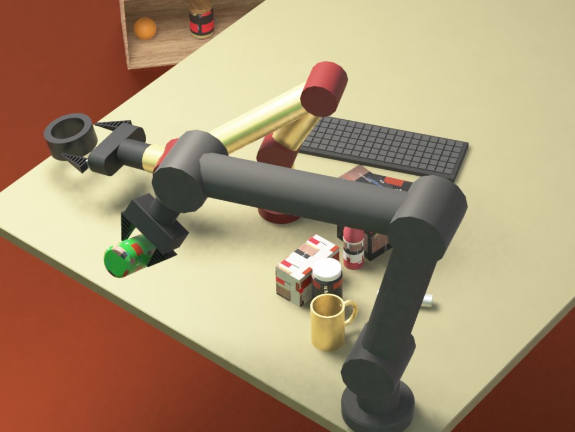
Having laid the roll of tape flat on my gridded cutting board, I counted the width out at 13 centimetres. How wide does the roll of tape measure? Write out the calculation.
Physical size ≈ 13.0 cm (given)
No estimate is needed, so the answer is 13.0 cm.
